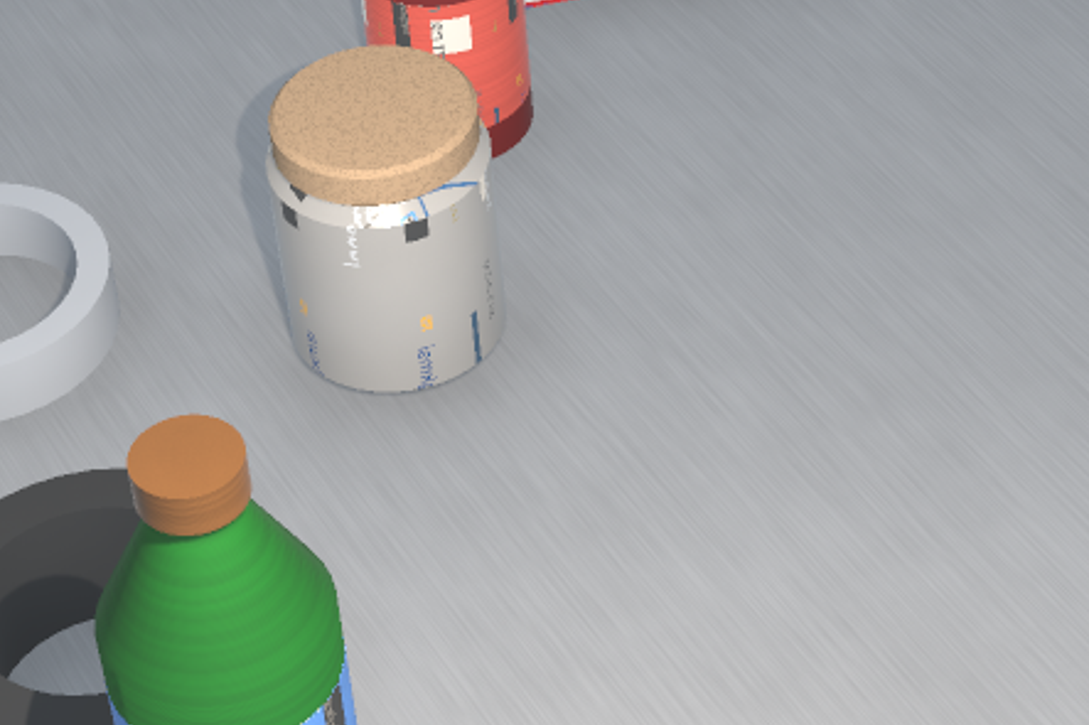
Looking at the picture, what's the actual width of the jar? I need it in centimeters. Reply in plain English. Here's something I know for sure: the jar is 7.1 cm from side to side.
7.1 centimetres
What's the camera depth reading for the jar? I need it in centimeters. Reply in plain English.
It's 106.8 centimetres away.
